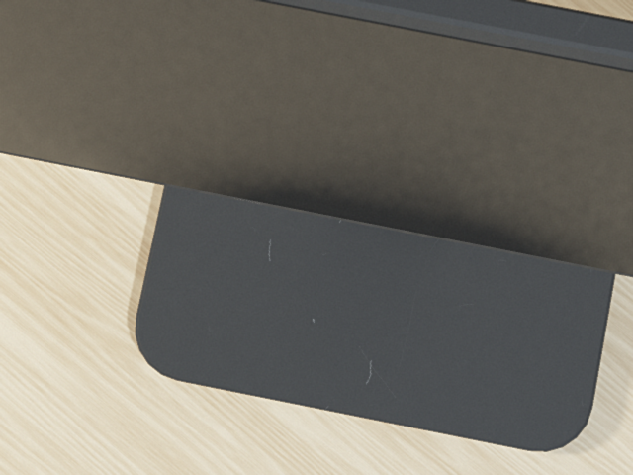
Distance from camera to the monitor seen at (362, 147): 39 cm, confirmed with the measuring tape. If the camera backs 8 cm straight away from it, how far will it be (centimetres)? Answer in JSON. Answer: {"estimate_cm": 47}
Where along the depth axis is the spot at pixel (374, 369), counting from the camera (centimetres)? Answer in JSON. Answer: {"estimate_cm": 59.7}
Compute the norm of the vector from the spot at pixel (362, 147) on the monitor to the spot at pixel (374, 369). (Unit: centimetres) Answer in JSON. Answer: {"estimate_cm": 22.2}
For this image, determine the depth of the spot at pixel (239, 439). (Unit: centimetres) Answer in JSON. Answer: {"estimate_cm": 60.2}
